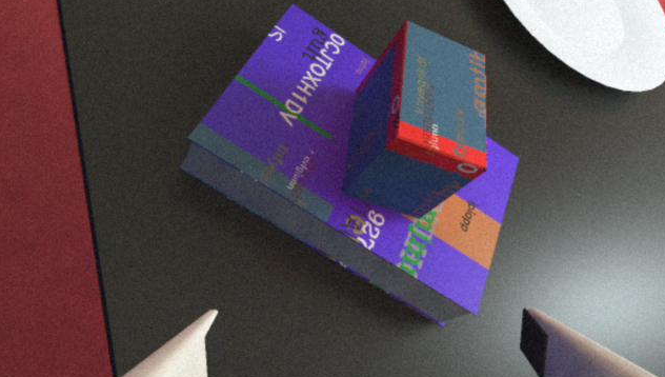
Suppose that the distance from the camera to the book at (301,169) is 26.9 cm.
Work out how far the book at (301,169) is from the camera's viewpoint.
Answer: 26.9 cm.
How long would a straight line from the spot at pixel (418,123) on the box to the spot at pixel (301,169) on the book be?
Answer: 7 cm.
